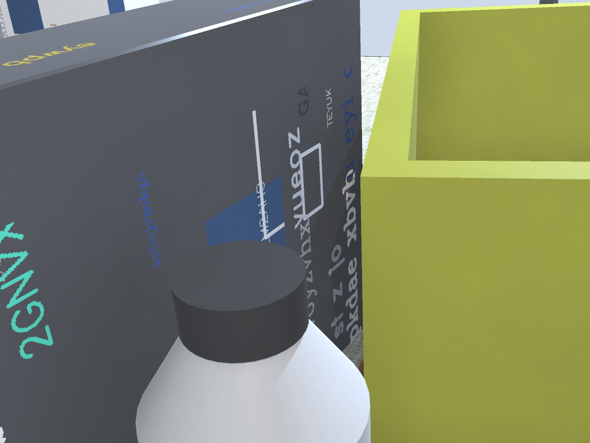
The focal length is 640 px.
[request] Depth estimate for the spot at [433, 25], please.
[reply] 436 millimeters.
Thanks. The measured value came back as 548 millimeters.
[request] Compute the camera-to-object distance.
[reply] 548 millimeters.
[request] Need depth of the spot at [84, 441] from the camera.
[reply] 220 millimeters.
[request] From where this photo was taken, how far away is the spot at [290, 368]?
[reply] 174 millimeters.
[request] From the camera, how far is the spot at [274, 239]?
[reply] 296 millimeters.
